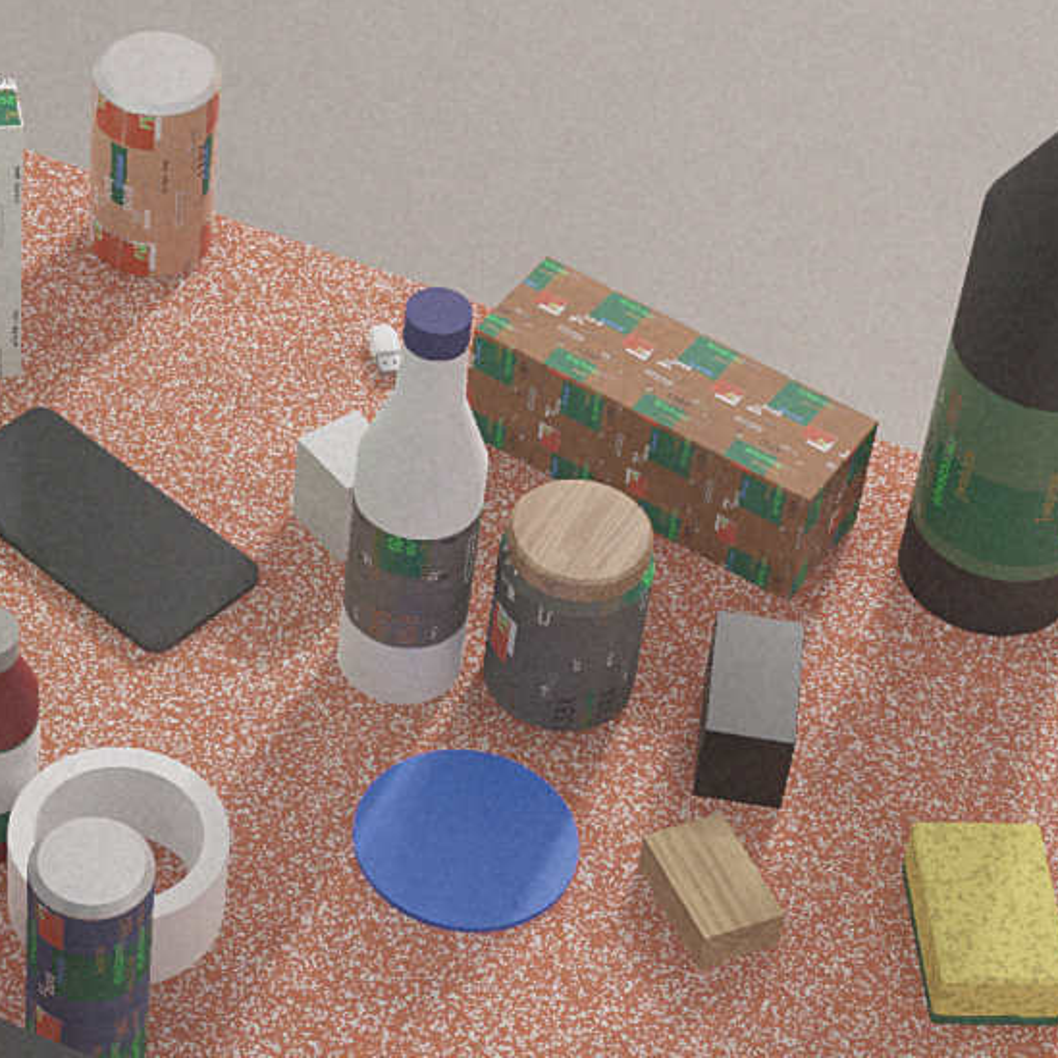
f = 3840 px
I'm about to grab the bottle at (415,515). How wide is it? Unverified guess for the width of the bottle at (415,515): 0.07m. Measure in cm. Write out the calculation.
Distance from the camera ≈ 174.6 cm
Edges: (353, 488), (481, 502)
Span in pixels = √((481 − 353)² + (502 − 488)²) = 129 px
Actual span = distance from the camera × span in pixels / focal length = 174.6 × 129 / 3840 = 5.9 cm
